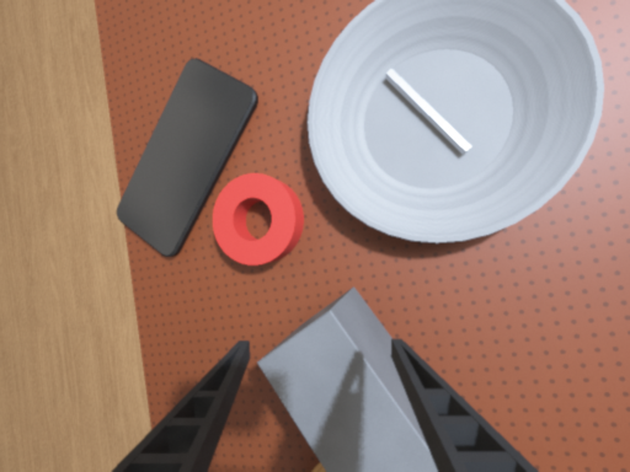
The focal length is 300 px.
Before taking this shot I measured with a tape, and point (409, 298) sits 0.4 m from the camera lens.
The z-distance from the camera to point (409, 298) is 0.4 m.
